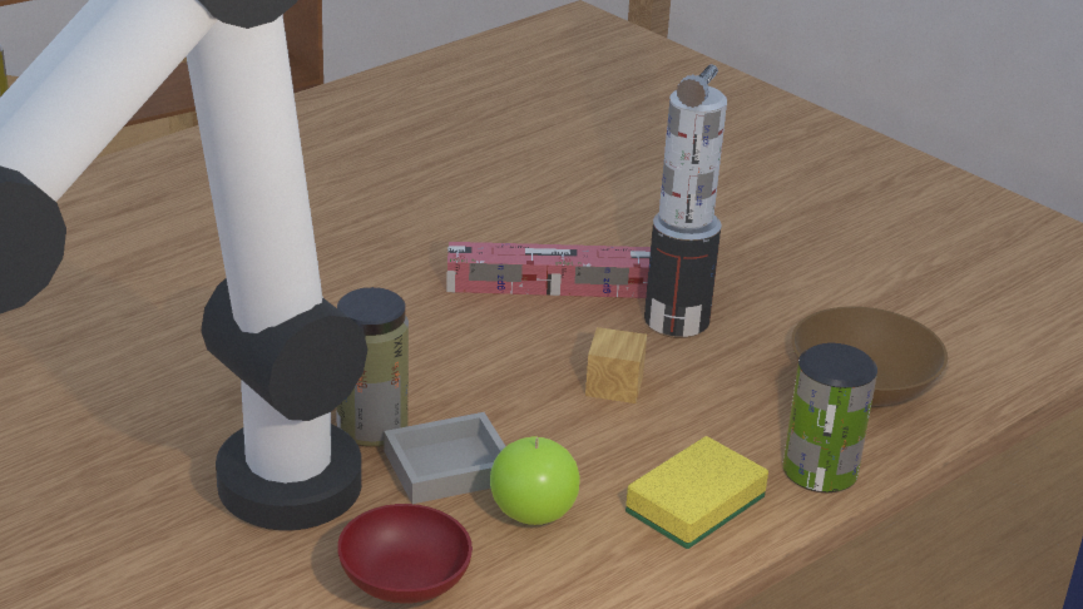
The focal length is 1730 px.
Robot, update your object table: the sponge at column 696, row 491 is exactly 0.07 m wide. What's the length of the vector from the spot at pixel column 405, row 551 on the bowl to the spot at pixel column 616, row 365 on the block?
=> 0.28 m
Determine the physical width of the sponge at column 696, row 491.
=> 0.07 m
